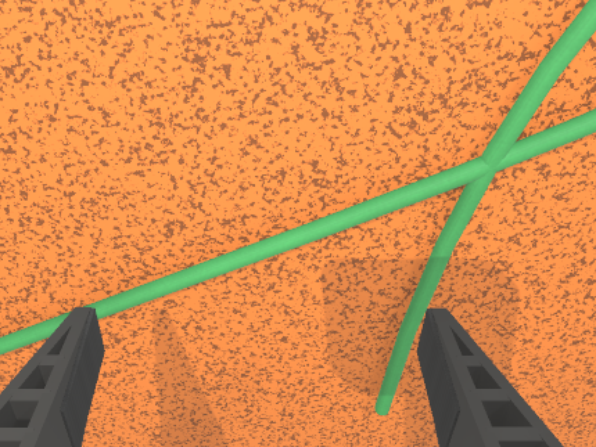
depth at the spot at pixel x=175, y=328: 7.2 inches.
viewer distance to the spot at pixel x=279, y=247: 6.2 inches.
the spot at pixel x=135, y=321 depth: 7.1 inches.
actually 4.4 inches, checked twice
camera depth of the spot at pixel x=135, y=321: 4.4 inches.
